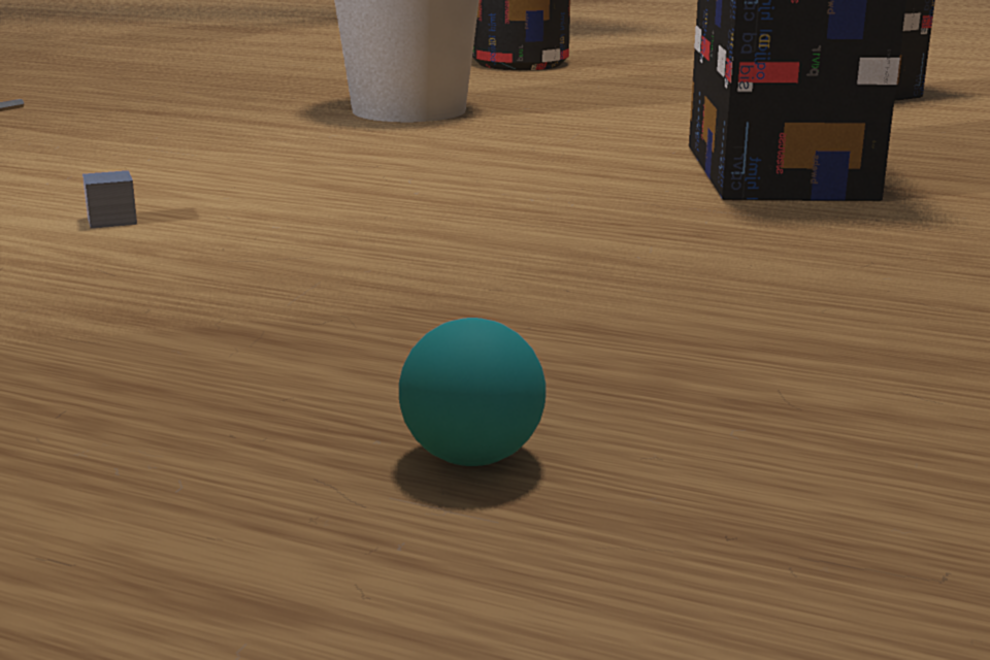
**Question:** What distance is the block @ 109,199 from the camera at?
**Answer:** Roughly 44.8 centimeters.

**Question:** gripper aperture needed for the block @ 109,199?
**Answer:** Close to 1.7 centimeters.

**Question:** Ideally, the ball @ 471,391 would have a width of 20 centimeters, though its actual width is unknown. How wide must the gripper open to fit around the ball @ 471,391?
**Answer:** 3.2 centimeters

